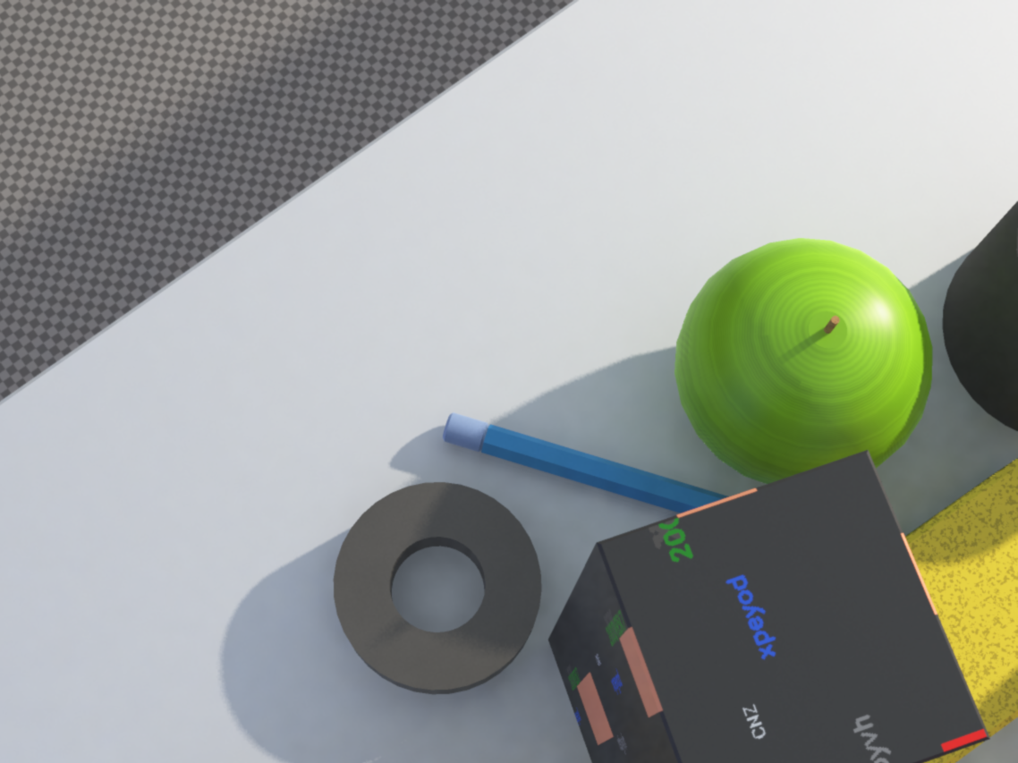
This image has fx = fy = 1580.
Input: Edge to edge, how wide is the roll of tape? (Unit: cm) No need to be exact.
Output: About 7 cm
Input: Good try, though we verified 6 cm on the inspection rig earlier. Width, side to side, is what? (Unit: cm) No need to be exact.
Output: 6 cm
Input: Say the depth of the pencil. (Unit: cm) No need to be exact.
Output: About 48 cm
